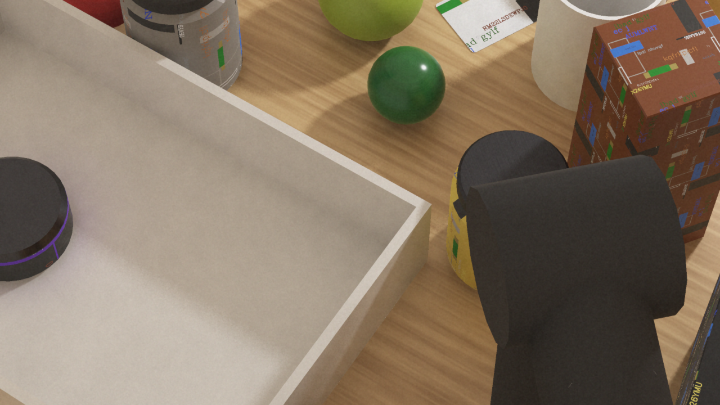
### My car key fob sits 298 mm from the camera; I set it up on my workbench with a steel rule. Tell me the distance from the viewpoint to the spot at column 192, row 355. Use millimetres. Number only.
1142

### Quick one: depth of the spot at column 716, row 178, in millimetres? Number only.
1123

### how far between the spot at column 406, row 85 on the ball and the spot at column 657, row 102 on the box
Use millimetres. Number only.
230

